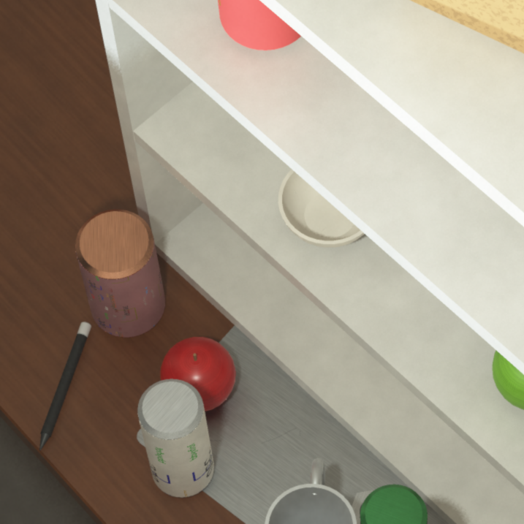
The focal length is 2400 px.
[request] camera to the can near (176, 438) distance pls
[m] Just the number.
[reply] 1.92
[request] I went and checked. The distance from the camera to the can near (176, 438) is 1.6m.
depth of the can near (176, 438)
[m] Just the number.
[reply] 1.6
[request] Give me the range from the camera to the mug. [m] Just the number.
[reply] 1.64
